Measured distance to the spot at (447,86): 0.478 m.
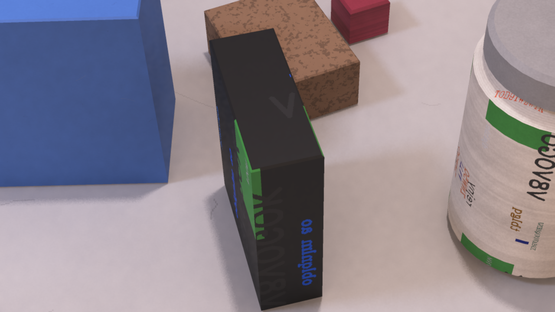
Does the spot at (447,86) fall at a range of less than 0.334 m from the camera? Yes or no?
no

